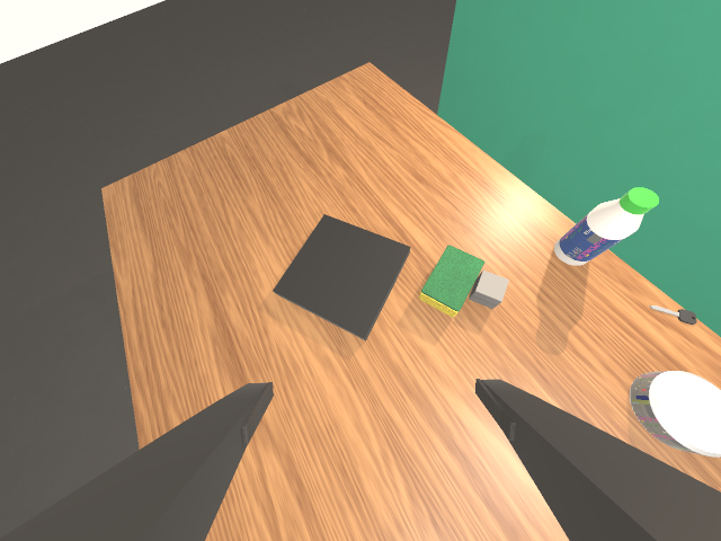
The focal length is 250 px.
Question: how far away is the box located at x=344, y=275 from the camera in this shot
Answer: 40.8 centimeters

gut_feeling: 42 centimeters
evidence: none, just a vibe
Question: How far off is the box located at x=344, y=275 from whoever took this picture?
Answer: 40.8 centimeters

